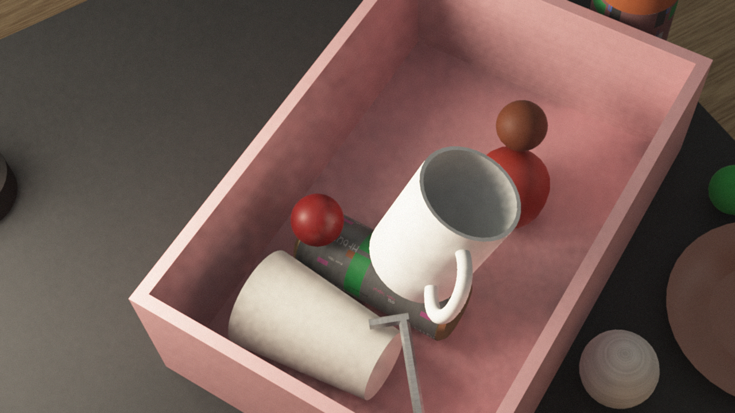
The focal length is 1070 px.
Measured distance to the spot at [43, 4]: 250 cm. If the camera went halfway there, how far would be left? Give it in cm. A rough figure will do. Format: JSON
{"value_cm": 125}
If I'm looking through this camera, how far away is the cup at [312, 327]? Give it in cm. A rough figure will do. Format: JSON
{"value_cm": 104}
